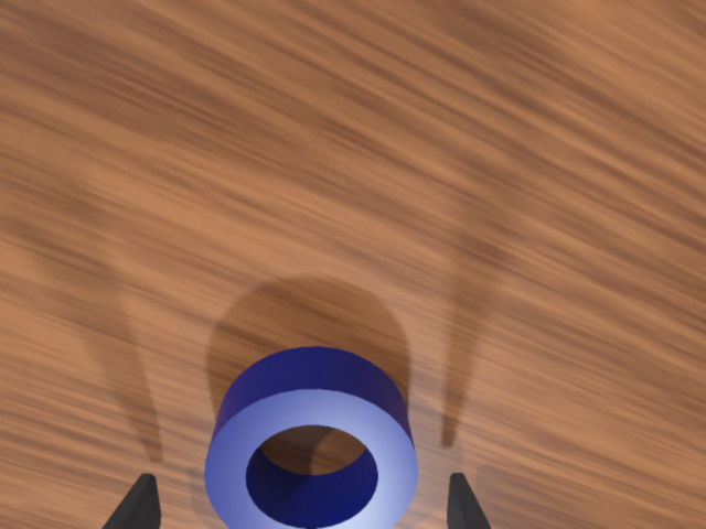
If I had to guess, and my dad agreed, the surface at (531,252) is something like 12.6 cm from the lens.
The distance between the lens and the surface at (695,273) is 14.6 cm.
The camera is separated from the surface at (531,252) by 14.1 cm.
